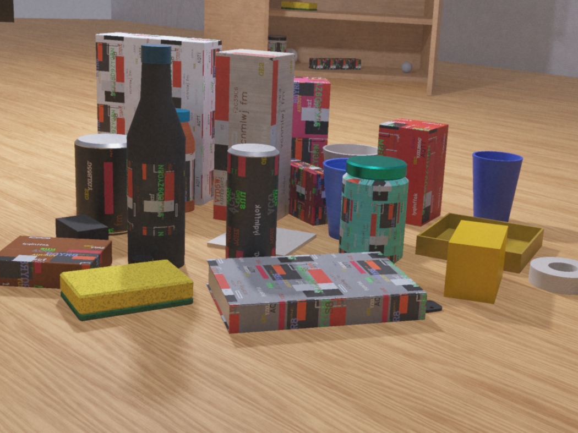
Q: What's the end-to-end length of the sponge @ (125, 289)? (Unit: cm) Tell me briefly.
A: Maybe 11.9 centimetres.
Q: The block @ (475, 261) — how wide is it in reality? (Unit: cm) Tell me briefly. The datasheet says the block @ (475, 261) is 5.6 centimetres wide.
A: From what you told me, 5.6 centimetres.
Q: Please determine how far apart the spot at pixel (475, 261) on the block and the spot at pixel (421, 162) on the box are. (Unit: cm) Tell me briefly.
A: It comes to 27.3 centimetres.
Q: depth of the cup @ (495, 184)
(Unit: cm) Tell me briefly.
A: The depth is 110.4 centimetres.
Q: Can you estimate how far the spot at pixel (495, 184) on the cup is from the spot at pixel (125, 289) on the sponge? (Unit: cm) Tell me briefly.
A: 53.9 centimetres
